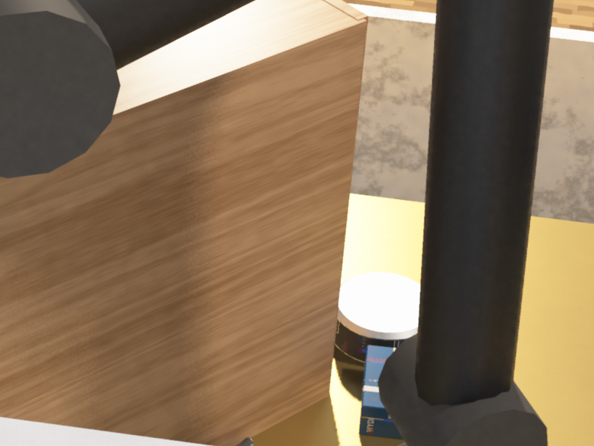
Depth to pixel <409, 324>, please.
About 1265 mm
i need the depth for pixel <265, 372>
About 1170 mm
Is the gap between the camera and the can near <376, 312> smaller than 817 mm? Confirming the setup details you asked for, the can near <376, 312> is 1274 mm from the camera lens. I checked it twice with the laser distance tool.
No
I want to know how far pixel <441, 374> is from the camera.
About 1025 mm
